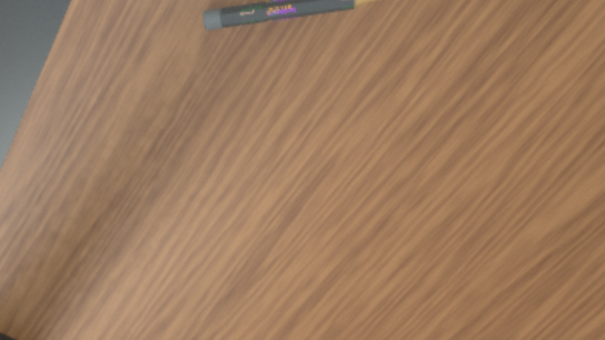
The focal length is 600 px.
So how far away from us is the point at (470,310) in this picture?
Approximately 41.6 cm

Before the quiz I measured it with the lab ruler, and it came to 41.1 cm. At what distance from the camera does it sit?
41.1 cm

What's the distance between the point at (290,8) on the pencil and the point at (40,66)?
Approximately 13.9 cm

